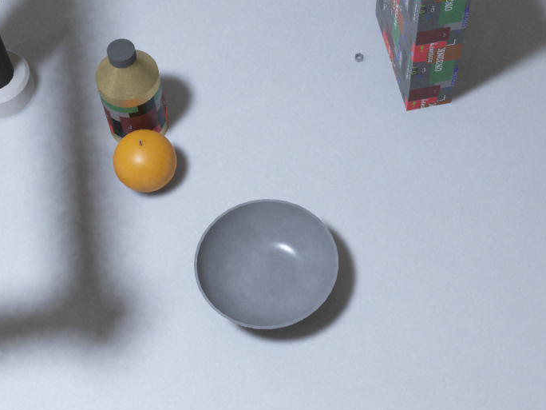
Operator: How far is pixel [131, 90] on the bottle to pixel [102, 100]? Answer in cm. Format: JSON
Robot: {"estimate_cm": 4.7}
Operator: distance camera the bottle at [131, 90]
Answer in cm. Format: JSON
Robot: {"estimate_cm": 115.9}
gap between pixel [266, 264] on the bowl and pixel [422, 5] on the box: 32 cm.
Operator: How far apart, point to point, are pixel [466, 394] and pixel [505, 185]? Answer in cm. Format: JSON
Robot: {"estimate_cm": 25.5}
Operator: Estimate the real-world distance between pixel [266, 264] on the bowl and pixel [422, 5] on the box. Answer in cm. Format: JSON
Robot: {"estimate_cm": 32}
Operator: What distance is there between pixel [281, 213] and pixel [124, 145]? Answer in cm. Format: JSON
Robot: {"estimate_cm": 18.9}
